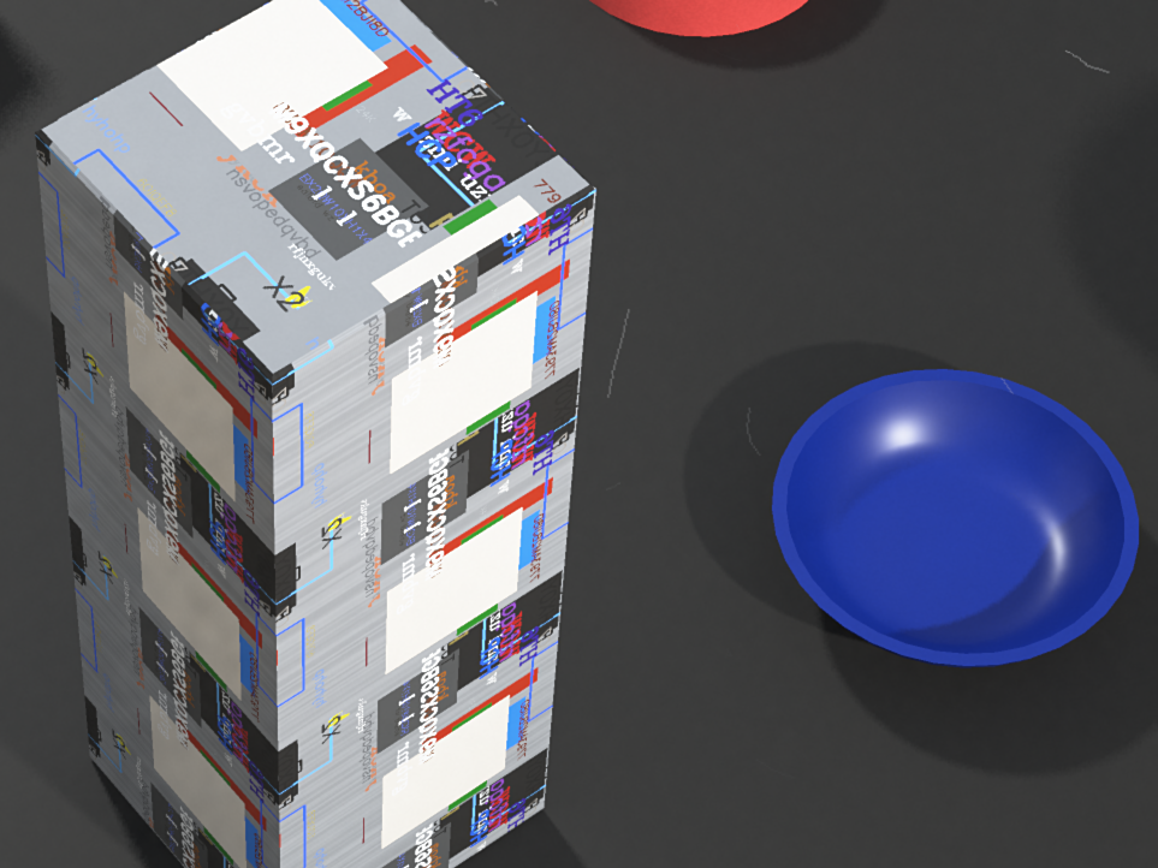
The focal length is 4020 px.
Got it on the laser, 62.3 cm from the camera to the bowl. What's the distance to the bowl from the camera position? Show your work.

Depth ≈ 62.3 cm (from the question)
There's nothing to calculate: the depth is 62.3 cm.
